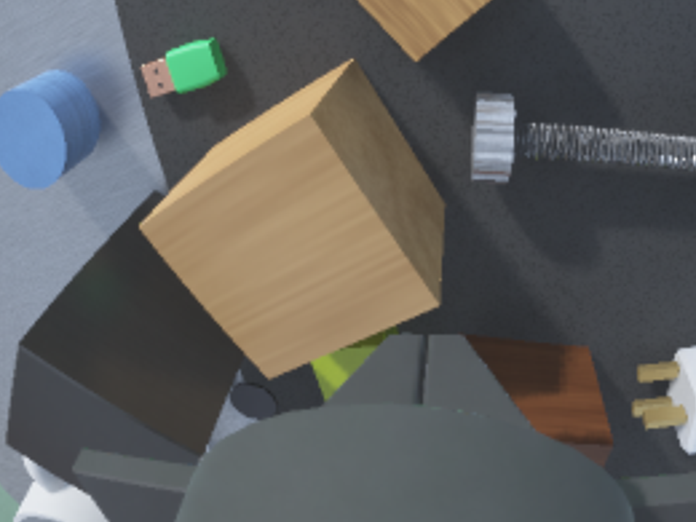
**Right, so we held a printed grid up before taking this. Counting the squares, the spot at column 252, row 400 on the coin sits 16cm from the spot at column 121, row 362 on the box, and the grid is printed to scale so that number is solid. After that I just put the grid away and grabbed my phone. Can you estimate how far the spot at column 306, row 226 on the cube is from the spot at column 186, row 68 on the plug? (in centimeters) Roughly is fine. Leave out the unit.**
11

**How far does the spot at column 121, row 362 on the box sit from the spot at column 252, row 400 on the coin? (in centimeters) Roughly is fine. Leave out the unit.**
16

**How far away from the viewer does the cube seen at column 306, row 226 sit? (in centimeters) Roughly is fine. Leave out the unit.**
20

